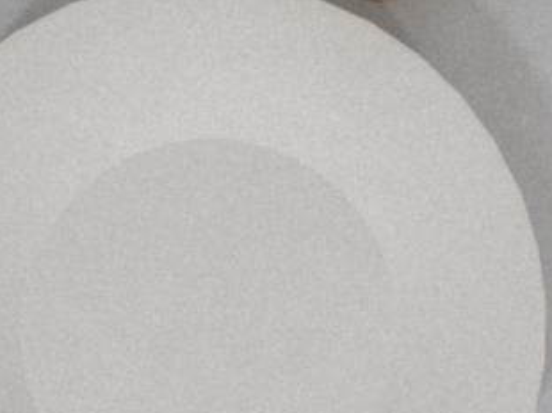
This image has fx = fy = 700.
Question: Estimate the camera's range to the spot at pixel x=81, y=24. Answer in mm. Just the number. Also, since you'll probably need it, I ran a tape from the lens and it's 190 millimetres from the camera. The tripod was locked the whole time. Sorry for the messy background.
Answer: 190

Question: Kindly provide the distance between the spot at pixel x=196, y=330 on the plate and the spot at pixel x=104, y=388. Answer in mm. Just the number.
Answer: 32

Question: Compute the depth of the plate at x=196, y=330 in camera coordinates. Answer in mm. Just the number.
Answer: 204

